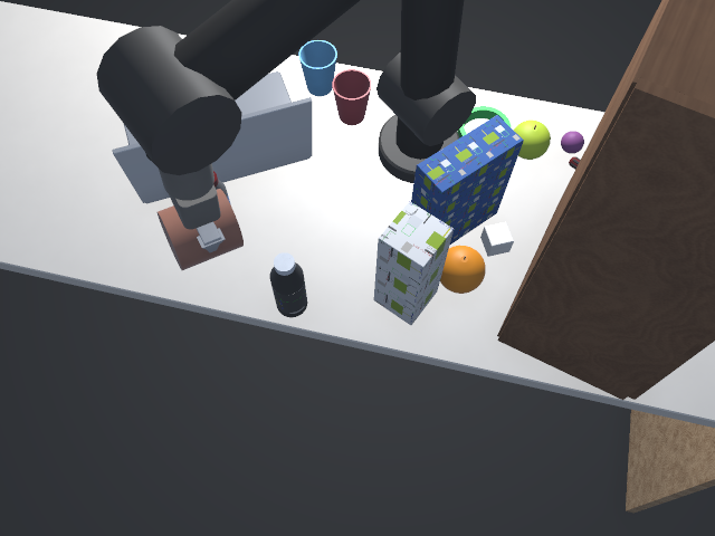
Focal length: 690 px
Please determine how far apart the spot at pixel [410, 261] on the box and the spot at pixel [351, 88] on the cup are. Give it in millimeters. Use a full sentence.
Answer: As the crow flies, the spot at pixel [410, 261] on the box to the spot at pixel [351, 88] on the cup is 467 millimeters.
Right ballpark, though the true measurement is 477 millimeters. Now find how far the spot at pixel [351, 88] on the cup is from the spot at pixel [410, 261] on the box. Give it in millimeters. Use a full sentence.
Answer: The straight-line distance between the spot at pixel [410, 261] on the box and the spot at pixel [351, 88] on the cup is 477 millimeters.
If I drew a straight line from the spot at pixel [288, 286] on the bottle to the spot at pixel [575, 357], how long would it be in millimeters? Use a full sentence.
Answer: The 3D distance between the spot at pixel [288, 286] on the bottle and the spot at pixel [575, 357] comes to 438 millimeters.
